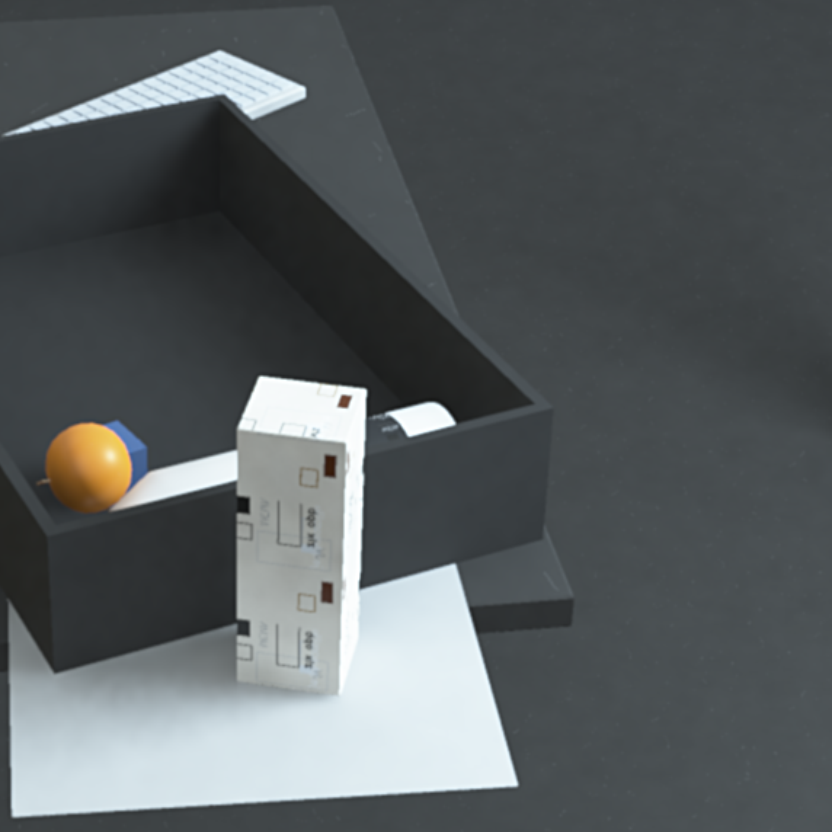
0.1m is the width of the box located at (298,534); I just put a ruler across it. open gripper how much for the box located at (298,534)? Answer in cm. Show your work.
Actual span ≈ 10.0 cm (given)
No estimate is needed, so the answer is 10.0 cm.
